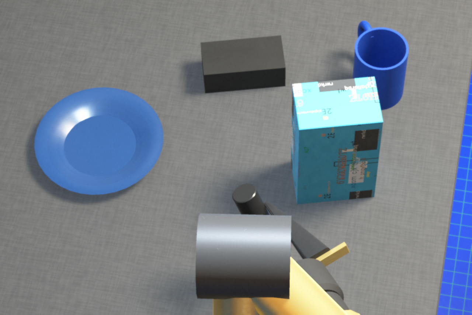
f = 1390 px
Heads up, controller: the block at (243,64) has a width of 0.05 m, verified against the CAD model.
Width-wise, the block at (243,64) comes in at 0.05 m.
